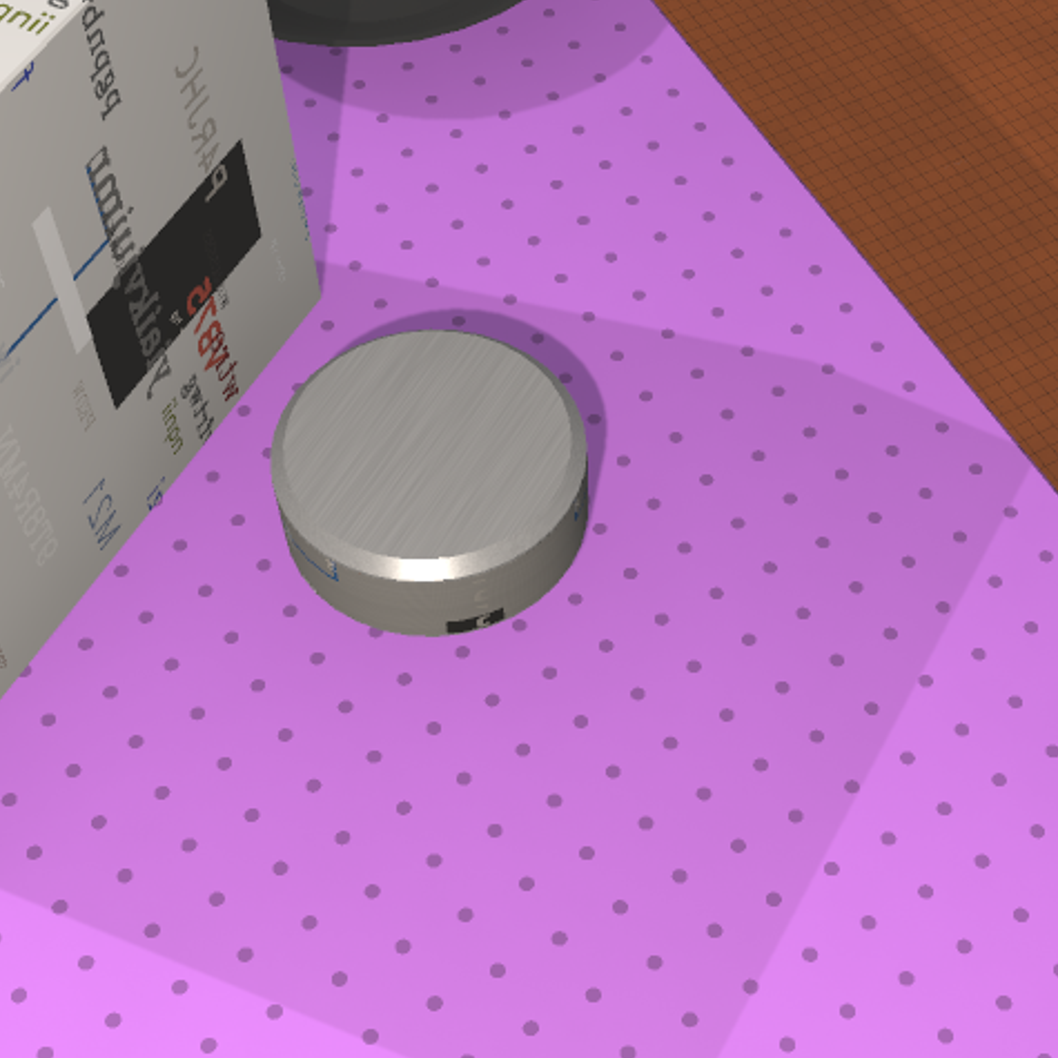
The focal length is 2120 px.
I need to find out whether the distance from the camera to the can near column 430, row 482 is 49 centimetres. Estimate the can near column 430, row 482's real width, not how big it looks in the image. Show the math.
Distance ≈ 56.3 cm
Endpoints: (272, 483), (586, 483)
Span in pixels = 586 - 272 = 314 px
Actual span = distance × span in pixels / focal length = 56.3 × 314 / 2120 = 8.3 cm
